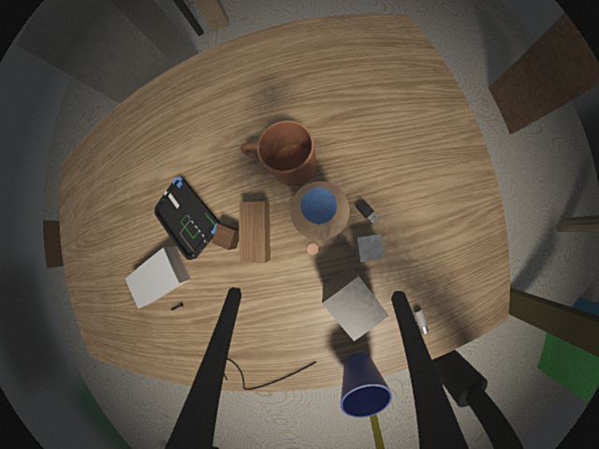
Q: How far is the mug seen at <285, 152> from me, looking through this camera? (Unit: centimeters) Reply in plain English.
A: The mug seen at <285, 152> sits 32.5 centimetres from the camera.
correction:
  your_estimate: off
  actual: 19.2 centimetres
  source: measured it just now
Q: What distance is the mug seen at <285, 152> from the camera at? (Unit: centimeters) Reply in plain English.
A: The distance between the lens and the mug seen at <285, 152> is 19.2 centimetres.
